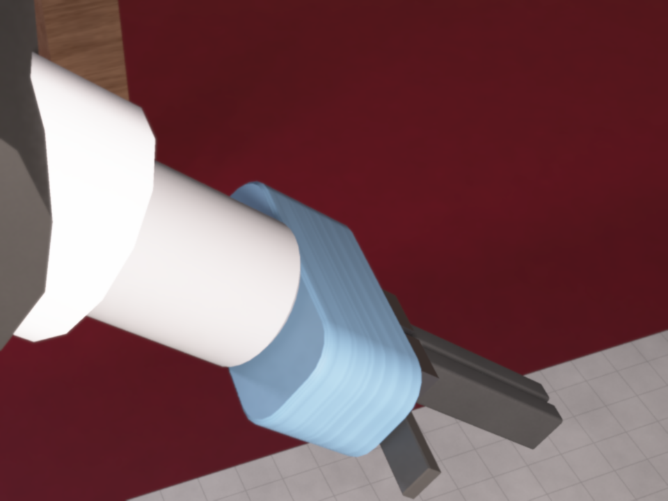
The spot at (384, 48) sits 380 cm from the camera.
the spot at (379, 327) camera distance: 51.6 cm
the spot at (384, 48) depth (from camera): 380 cm
